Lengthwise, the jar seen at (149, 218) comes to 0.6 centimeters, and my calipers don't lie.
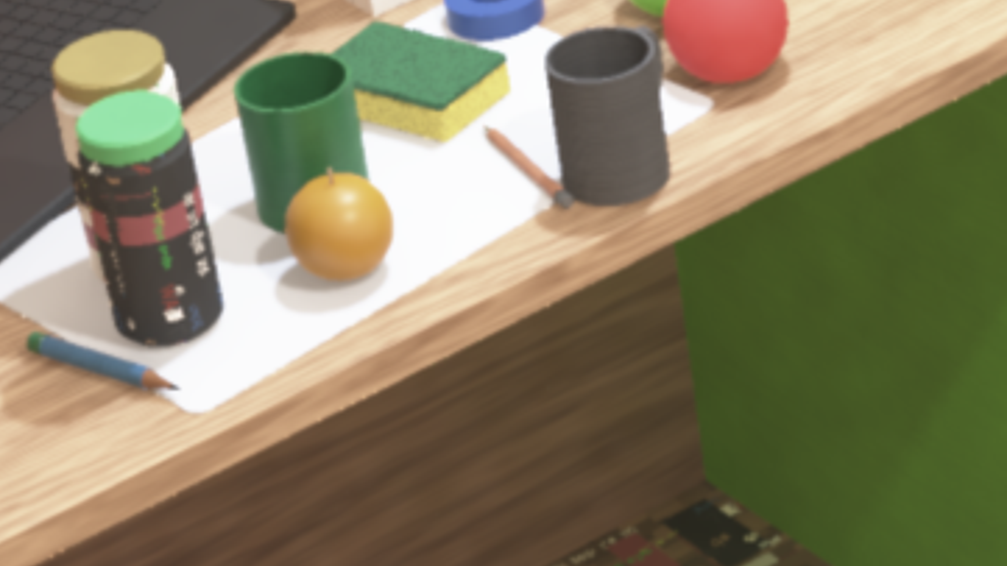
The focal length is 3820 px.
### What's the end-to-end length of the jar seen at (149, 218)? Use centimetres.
I think there's been a mix-up: it looks like 15 centimeters, not 0.6 centimeters.

